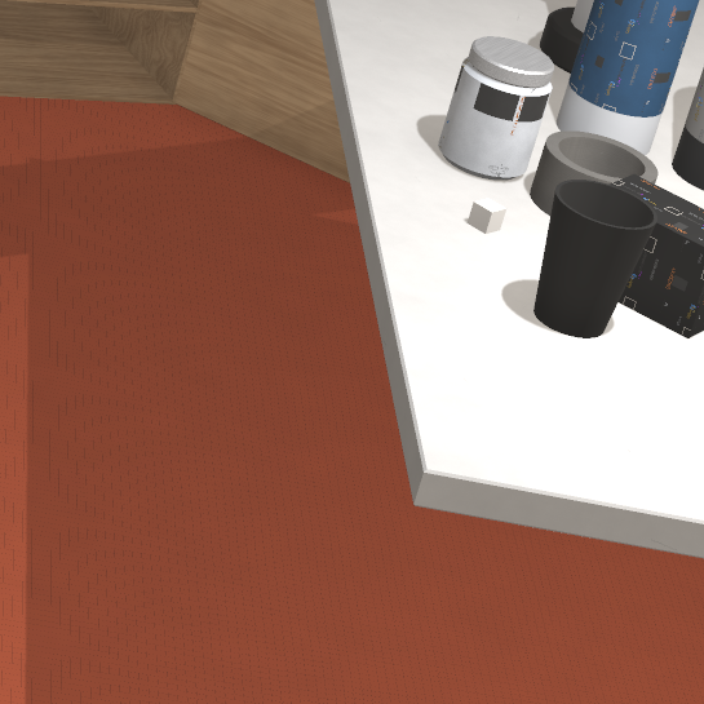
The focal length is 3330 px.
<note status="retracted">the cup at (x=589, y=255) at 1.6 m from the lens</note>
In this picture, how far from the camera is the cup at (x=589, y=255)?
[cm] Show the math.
Actual span ≈ 6.9 cm
Endpoints: (547, 240), (629, 278)
Span in the image = √((629 − 547)² + (278 − 240)²) = 90 px
Distance = focal length × actual span / span in the image = 3330 × 6.9 / 90 = 255.3 cm
